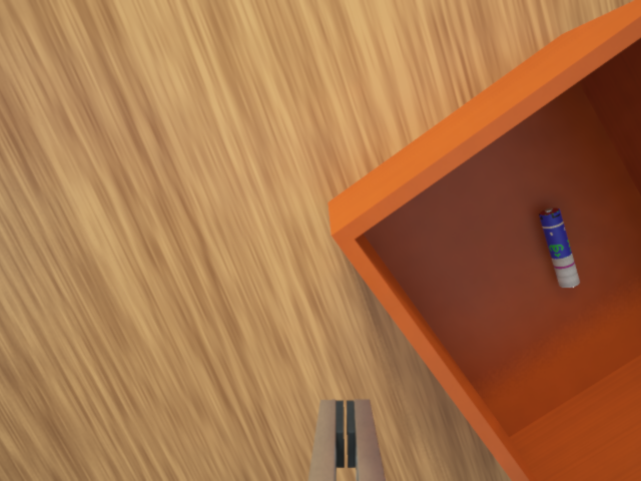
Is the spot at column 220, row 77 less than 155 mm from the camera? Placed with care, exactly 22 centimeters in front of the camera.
no
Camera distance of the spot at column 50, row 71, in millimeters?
220 mm
